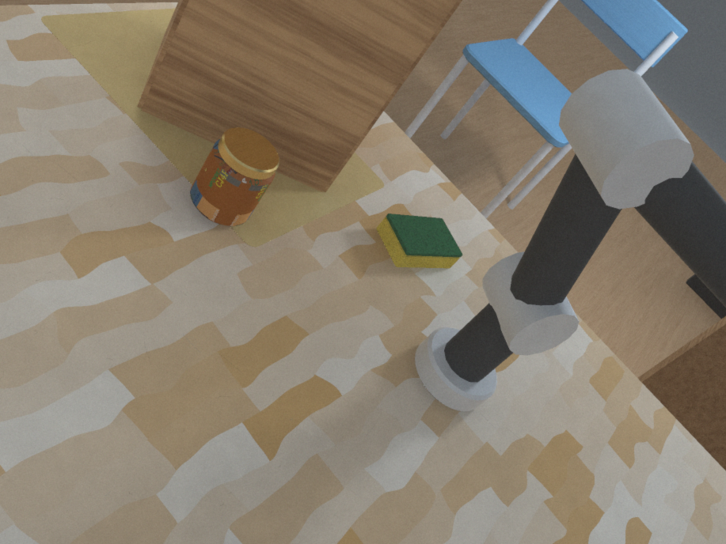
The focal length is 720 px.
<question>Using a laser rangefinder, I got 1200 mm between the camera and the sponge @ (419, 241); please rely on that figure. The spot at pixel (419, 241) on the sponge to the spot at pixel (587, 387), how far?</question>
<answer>406 mm</answer>
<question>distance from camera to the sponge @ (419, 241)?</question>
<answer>1200 mm</answer>
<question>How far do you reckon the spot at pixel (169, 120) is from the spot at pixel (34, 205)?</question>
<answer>291 mm</answer>
